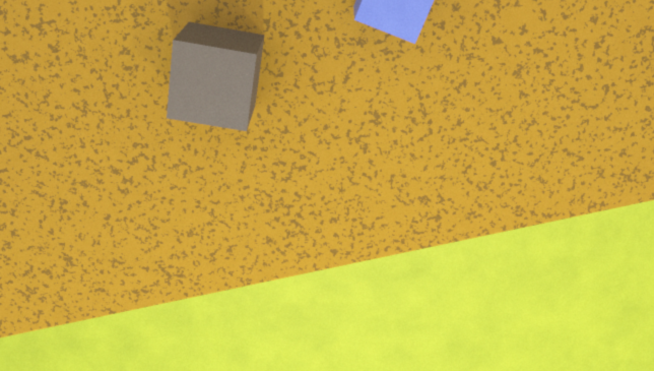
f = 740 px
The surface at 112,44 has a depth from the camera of 17.4 in.
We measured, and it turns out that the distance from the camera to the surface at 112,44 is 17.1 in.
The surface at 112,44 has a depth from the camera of 17.1 in.
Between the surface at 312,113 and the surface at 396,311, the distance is 32 in.
